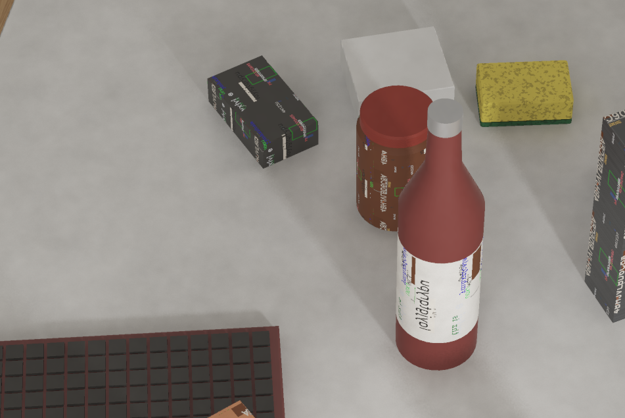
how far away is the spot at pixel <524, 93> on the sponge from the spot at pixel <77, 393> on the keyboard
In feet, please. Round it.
About 2 feet apart.
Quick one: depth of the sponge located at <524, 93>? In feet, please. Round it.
8 feet or so.
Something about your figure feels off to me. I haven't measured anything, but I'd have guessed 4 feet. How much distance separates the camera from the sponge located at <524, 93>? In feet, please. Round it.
8 feet or so.
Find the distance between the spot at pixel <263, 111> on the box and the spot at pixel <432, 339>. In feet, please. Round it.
1 foot or so.
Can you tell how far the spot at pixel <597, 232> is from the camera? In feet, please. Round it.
7 feet.
